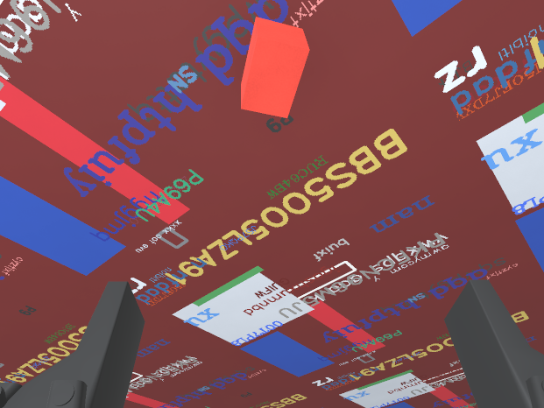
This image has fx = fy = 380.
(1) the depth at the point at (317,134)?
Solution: 0.238 metres
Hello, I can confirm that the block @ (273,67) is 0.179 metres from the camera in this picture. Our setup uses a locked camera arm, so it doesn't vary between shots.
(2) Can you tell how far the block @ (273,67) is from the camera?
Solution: 0.179 metres
